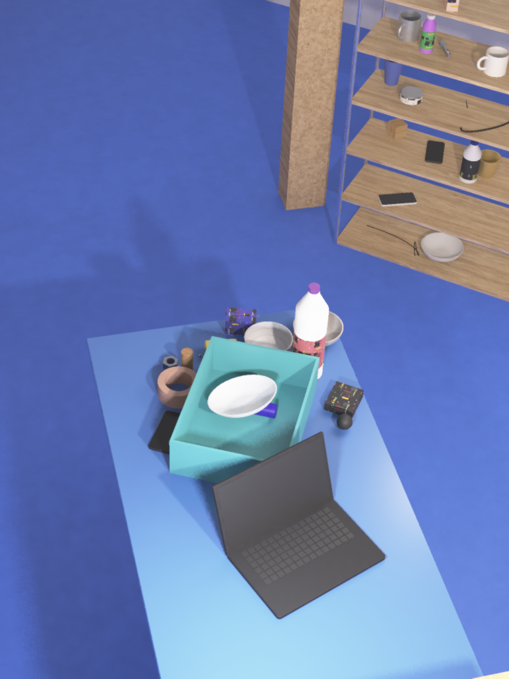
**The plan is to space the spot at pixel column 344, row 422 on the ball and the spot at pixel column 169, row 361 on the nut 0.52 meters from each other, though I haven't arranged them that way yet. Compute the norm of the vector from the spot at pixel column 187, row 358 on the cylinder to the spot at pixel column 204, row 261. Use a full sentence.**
The distance from the spot at pixel column 187, row 358 on the cylinder to the spot at pixel column 204, row 261 is 1.65 meters.

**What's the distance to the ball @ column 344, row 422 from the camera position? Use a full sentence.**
The z-distance from the camera to the ball @ column 344, row 422 is 3.35 meters.

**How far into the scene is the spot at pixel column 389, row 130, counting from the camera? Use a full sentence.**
The distance between the lens and the spot at pixel column 389, row 130 is 4.95 meters.

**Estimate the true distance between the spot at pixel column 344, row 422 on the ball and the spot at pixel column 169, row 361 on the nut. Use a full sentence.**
The vector from the spot at pixel column 344, row 422 on the ball to the spot at pixel column 169, row 361 on the nut has a length of 0.53 meters.

